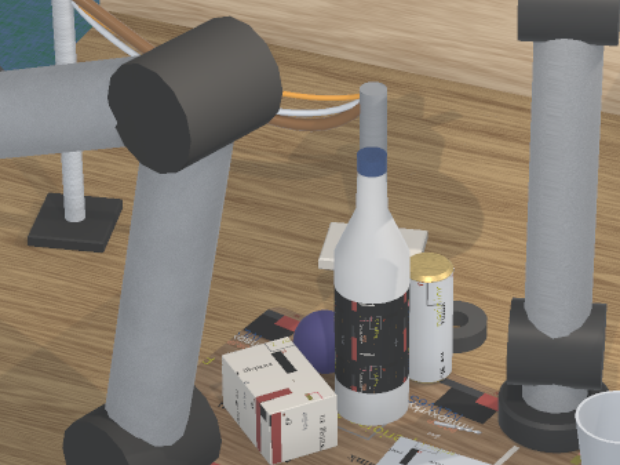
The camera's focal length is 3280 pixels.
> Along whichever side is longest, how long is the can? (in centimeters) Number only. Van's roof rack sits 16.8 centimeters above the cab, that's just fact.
14
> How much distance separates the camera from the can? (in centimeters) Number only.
336
